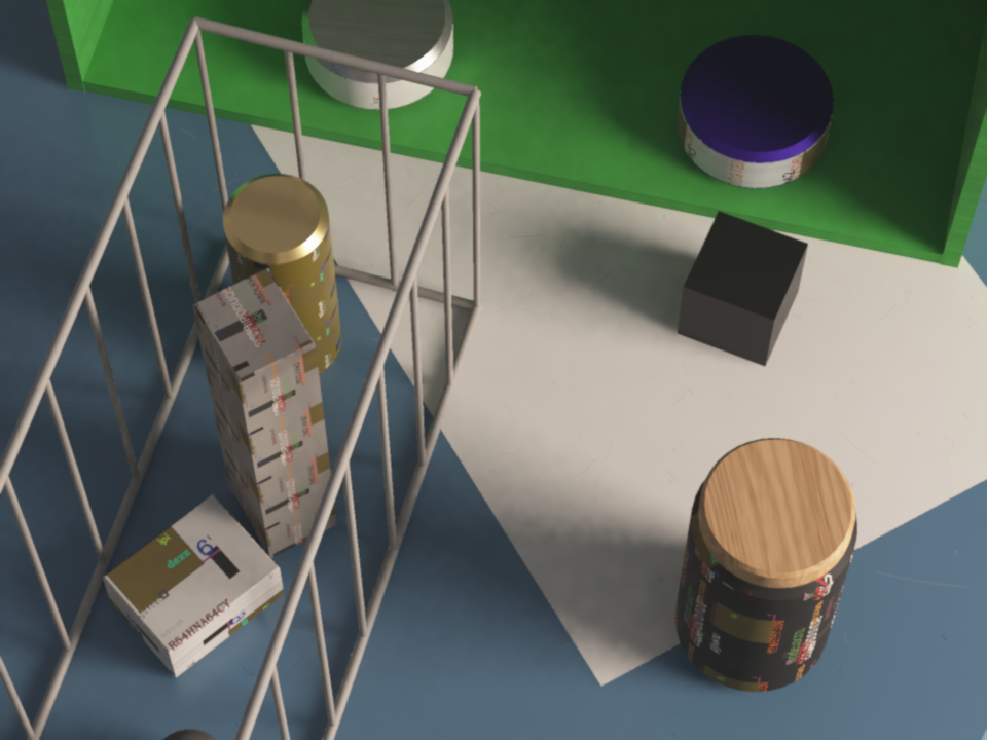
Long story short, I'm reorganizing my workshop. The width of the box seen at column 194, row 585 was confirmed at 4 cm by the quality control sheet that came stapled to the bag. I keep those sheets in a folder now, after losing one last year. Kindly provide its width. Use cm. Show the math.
Physical span ≈ 4.0 cm, as given
No estimate is needed, so the answer is 4.0 cm.
